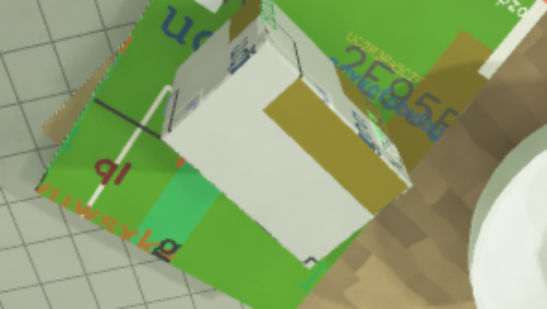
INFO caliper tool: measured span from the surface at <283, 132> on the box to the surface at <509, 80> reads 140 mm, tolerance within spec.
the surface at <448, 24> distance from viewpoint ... 300 mm
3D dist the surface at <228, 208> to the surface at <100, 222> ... 59 mm
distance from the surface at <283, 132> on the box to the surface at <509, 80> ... 140 mm
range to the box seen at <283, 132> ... 241 mm
